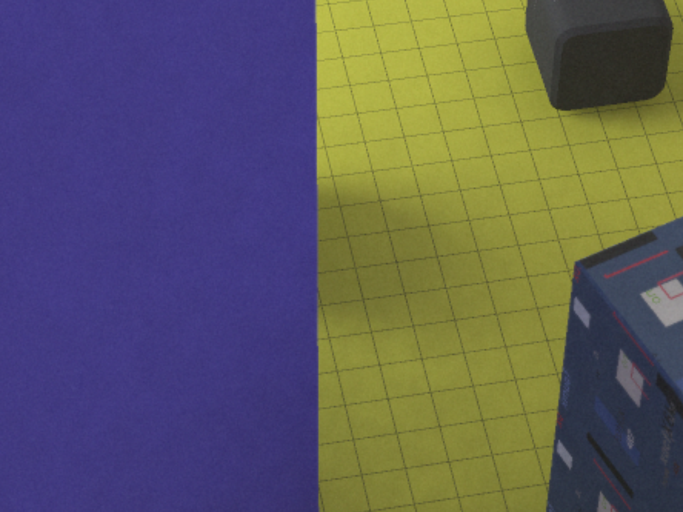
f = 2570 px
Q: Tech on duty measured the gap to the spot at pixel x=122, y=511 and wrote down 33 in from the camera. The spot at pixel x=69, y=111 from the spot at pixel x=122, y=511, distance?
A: Approximately 7.5 in
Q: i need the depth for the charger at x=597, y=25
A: Approximately 46.1 in
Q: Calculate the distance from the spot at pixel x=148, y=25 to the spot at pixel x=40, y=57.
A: Approximately 1.8 in
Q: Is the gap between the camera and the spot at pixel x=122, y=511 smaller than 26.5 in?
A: Nope
